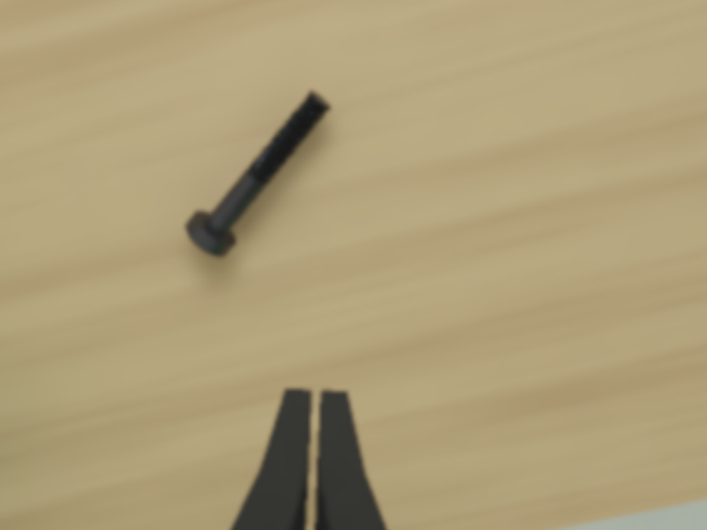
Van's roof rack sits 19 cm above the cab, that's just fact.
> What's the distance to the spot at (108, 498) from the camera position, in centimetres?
Around 16.5 cm.
